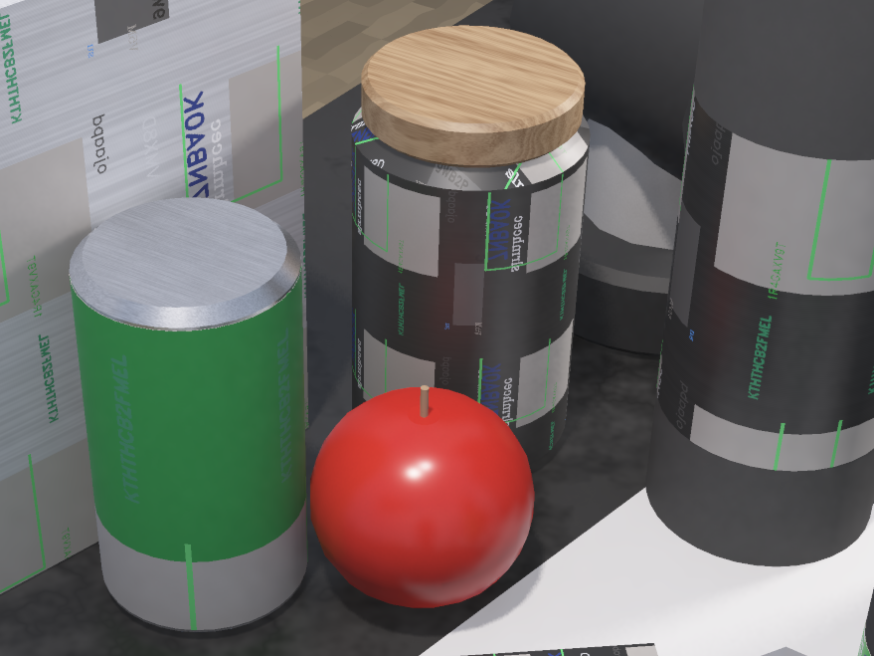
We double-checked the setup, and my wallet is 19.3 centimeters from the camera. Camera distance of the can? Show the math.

Actual span ≈ 13.2 cm
Opposite edges: (177, 199), (225, 629)
Span in the image = sqrt((225 - 177)^2 + (629 - 199)^2) = 433 px
Focal length ≈ 1890 px
Distance from the camera = focal length * actual span / span in the image = 1890 * 13.2 / 433 = 57.6 cm
